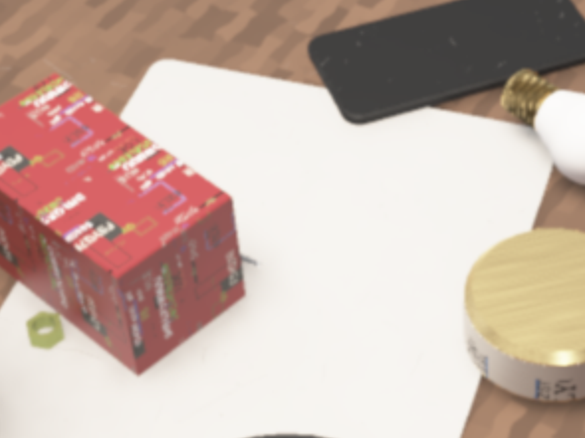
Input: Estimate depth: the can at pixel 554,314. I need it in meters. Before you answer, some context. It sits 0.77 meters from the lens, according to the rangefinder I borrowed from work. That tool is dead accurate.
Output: 0.77 meters
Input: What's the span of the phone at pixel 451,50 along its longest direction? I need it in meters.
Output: about 0.15 meters
